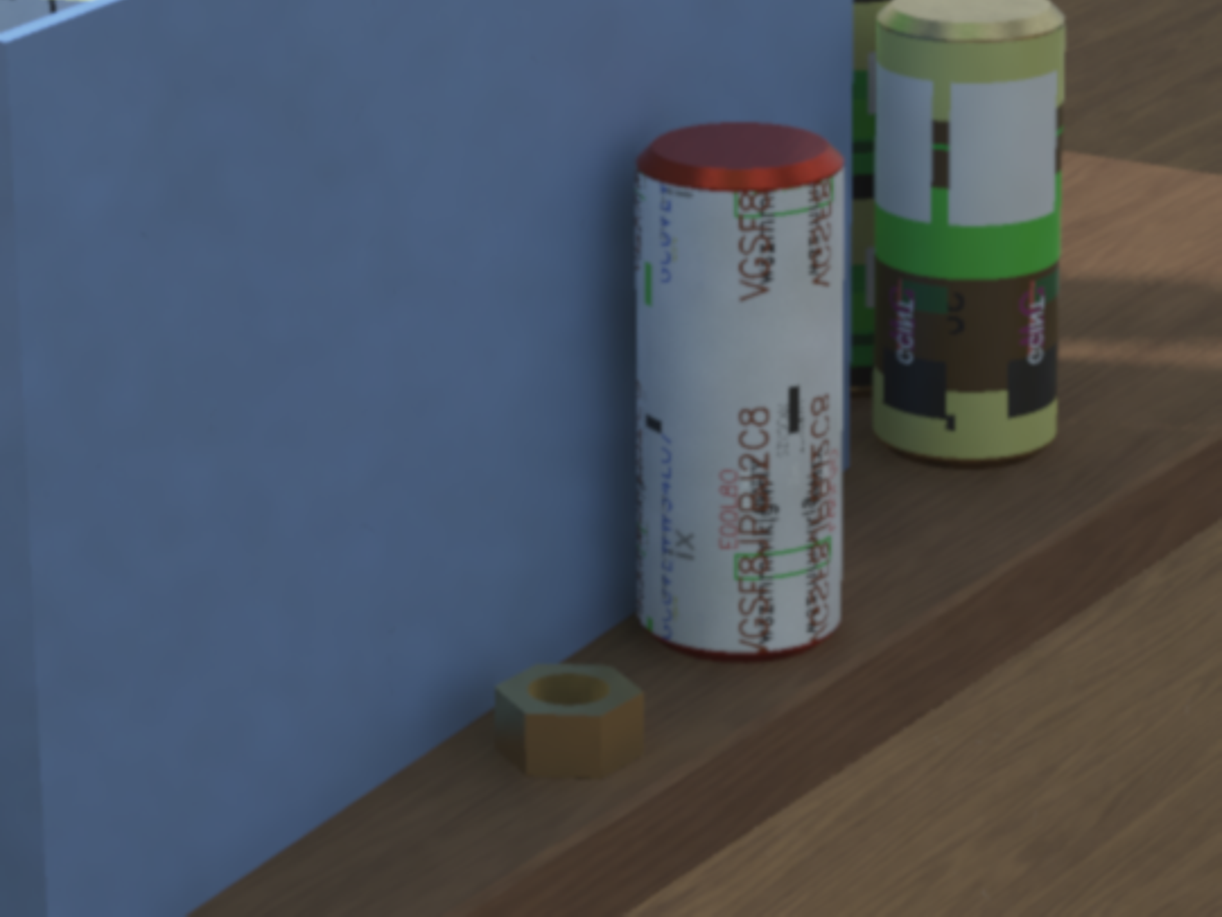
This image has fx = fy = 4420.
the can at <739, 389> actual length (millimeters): 140
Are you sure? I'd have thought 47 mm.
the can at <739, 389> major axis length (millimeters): 140
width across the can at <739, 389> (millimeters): 52
